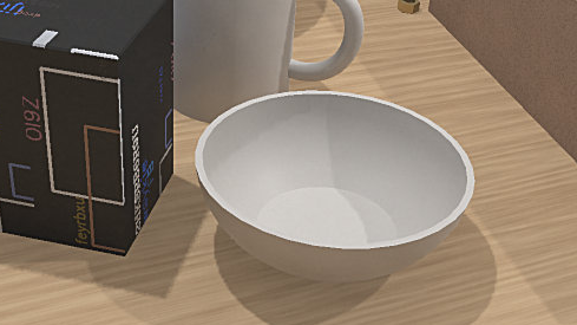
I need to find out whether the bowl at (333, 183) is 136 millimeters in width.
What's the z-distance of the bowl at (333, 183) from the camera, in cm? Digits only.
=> 42.5
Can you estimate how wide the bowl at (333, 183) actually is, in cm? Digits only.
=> 11.1
